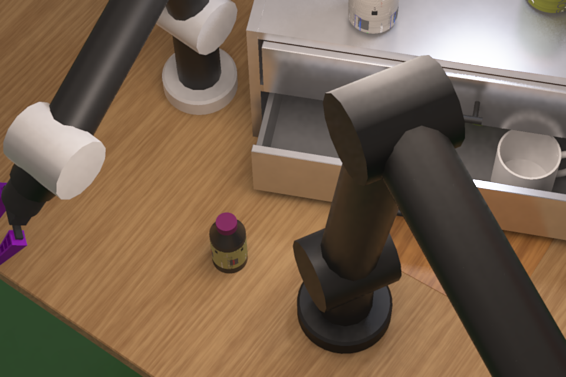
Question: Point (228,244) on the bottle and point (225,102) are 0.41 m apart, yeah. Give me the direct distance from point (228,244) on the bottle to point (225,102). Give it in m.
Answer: 0.41

